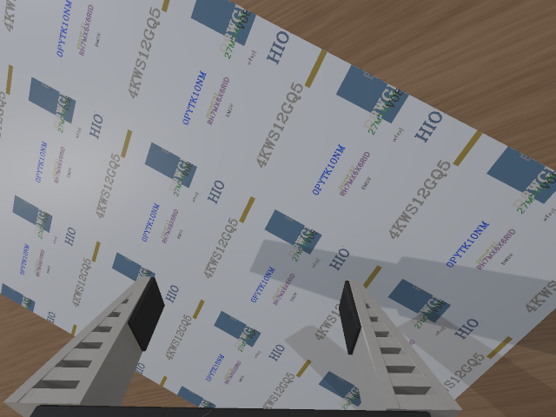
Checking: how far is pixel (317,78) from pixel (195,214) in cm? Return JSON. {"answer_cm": 8.3}
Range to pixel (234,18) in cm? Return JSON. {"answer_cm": 10.4}
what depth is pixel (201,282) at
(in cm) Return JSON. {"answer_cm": 14.2}
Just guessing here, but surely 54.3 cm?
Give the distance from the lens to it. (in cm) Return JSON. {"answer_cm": 14.2}
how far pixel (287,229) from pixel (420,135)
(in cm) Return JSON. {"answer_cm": 6.8}
